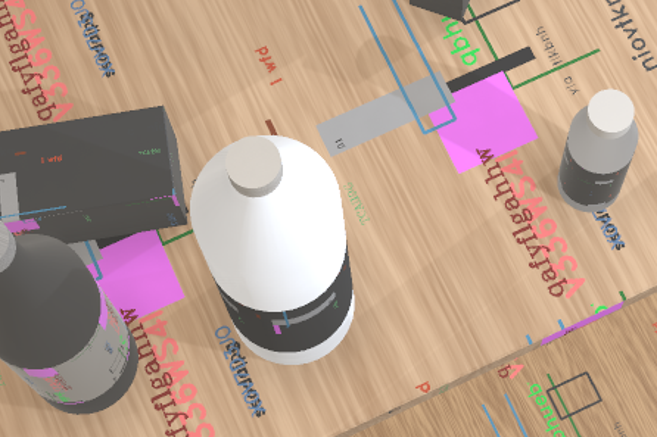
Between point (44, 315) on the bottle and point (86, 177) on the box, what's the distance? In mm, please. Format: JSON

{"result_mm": 195}

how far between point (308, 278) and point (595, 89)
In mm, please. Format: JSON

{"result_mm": 349}

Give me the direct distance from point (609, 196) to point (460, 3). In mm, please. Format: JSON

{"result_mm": 181}

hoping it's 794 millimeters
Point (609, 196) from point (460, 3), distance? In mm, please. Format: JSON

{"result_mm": 181}

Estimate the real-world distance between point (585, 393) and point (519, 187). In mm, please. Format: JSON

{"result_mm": 672}

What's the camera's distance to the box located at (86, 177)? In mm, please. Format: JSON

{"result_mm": 1163}

